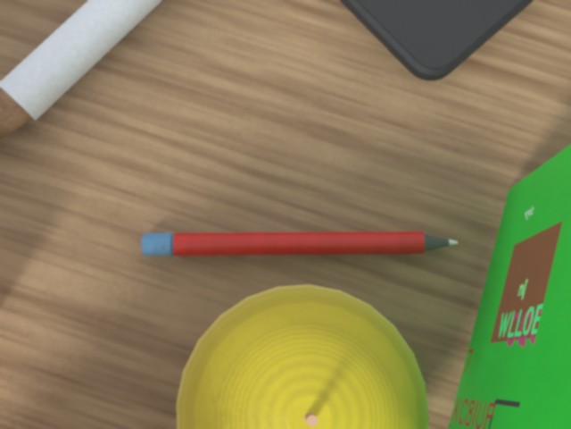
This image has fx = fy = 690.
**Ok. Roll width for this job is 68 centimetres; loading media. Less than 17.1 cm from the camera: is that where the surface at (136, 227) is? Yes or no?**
No.

